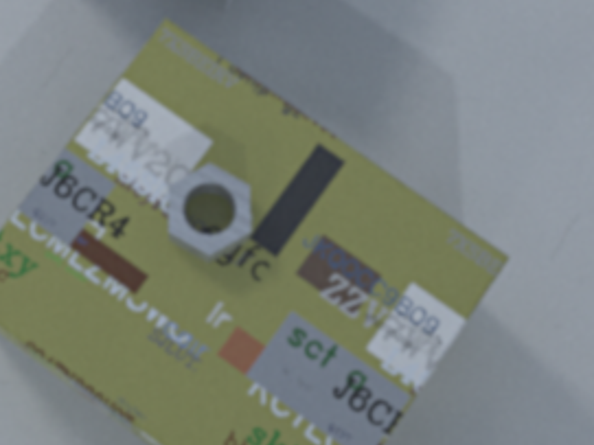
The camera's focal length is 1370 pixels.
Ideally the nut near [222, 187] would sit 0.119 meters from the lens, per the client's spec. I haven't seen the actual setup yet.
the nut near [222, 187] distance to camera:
0.324 meters.
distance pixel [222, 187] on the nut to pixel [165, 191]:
0.016 meters.
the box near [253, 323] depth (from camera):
0.327 meters.
